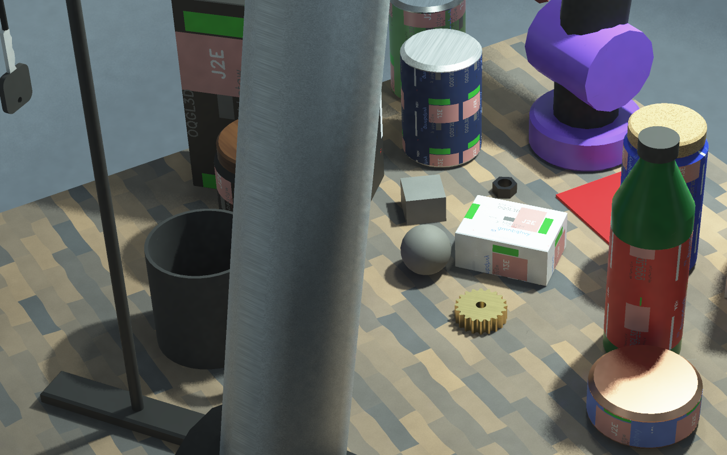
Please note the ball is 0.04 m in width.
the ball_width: 0.04 m
